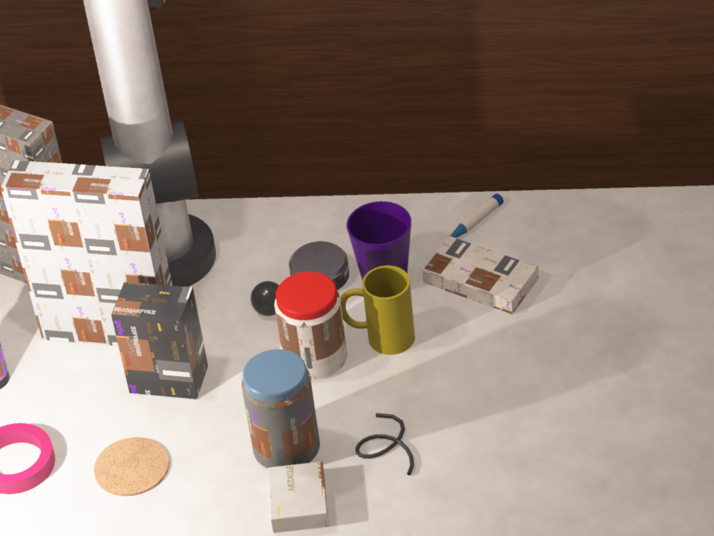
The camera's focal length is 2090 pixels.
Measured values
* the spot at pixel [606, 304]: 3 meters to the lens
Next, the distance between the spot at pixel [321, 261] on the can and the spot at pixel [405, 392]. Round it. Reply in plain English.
It comes to 0.3 meters.
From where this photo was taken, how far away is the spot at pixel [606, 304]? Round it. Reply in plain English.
According to the information above, 3 meters.
